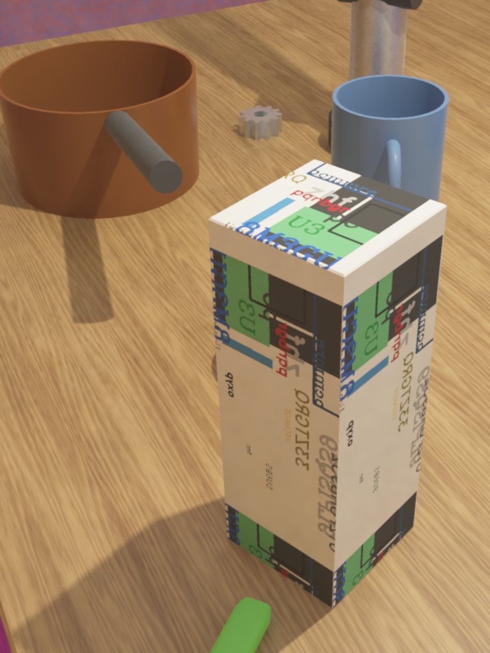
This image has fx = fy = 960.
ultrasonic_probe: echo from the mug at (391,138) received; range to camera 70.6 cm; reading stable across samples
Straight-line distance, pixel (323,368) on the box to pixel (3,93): 53.8 cm.
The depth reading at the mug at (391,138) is 70.6 cm.
